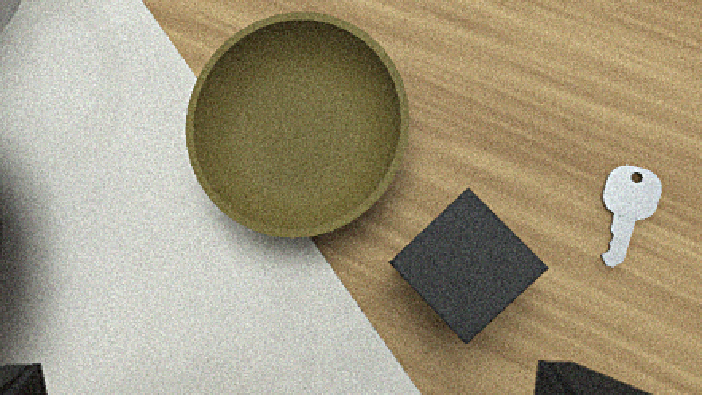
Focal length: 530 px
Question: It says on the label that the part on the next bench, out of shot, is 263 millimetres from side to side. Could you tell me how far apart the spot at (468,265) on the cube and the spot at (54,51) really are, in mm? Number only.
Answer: 198

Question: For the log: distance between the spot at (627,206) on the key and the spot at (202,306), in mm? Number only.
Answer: 165

